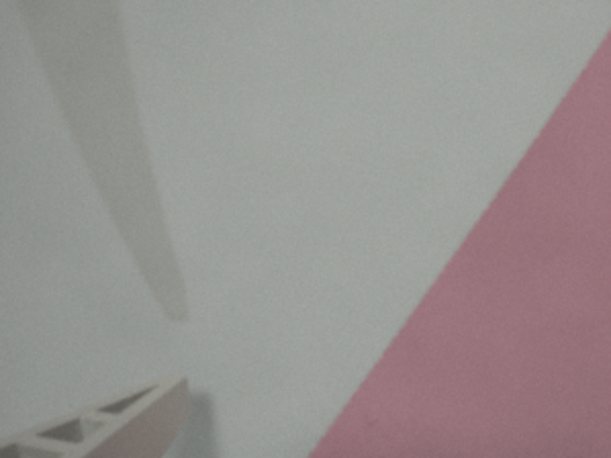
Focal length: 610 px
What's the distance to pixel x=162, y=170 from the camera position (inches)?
5
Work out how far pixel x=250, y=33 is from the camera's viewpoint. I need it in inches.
4.6
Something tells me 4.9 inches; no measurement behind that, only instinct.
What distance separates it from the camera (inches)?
4.6
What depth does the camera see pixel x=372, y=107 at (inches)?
4.5
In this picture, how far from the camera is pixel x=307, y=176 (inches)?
4.8
